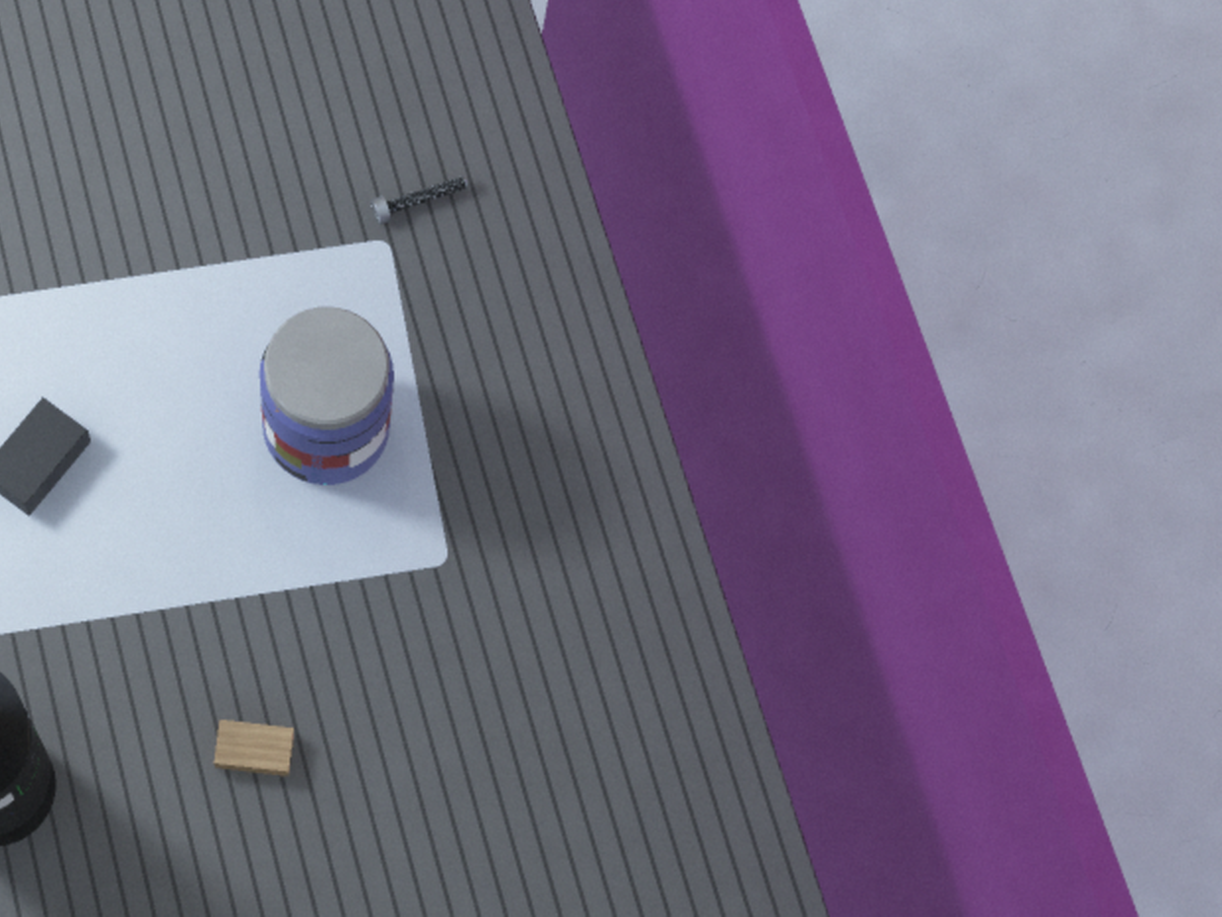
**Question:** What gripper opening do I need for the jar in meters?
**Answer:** 0.08

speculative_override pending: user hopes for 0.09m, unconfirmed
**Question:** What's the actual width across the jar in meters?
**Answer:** 0.08

